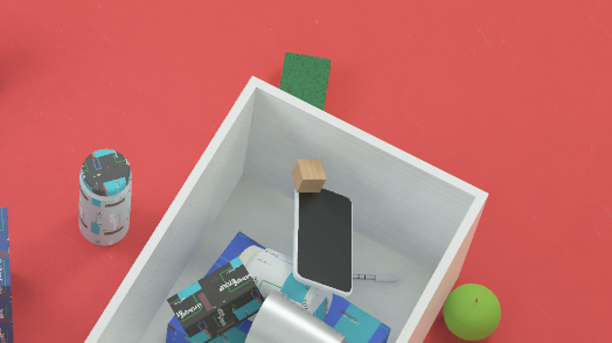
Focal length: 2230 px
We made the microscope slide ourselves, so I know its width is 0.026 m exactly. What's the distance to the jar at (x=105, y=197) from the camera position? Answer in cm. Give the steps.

Actual span: about 6.0 cm
Endpoints: (79, 196), (130, 197)
Apparent span = sqrt((130 - 79)^2 + (197 - 196)^2) = 51 px
Distance = focal length * actual span / apparent span = 2230 * 6.0 / 51 = 262.4 cm
